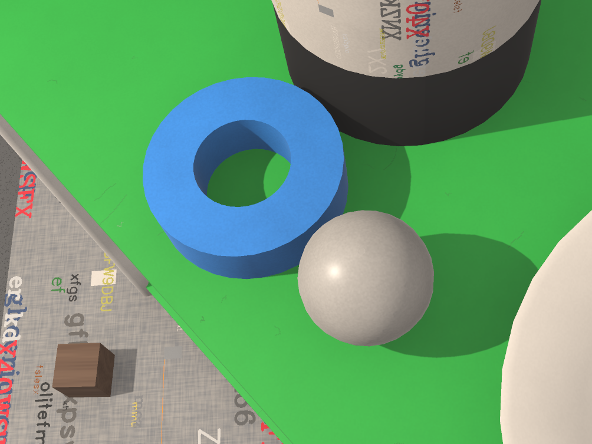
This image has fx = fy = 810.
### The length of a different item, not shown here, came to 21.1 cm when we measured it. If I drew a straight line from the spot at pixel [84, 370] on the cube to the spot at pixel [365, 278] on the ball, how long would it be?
40.5 cm

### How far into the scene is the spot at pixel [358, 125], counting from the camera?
27.4 cm

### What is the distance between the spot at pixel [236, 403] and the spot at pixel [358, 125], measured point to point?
35.5 cm

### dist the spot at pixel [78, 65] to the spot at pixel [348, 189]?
11.8 cm

